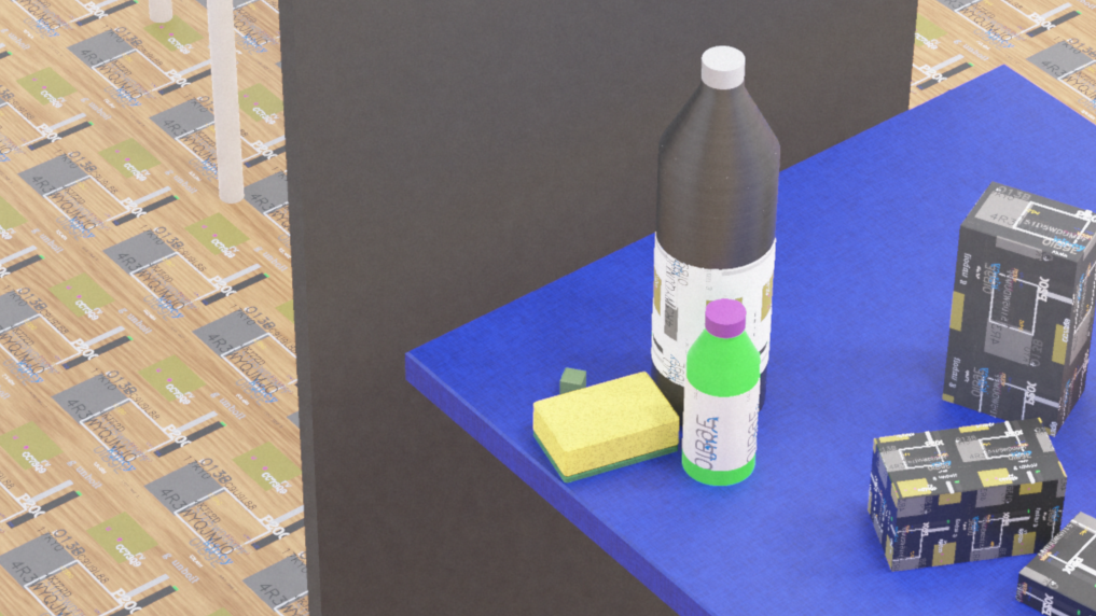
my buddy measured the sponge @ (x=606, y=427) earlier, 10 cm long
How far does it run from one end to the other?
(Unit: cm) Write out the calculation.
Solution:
Physical span = 10.0 cm, as given
No estimate is needed, so the answer is 10.0 cm.
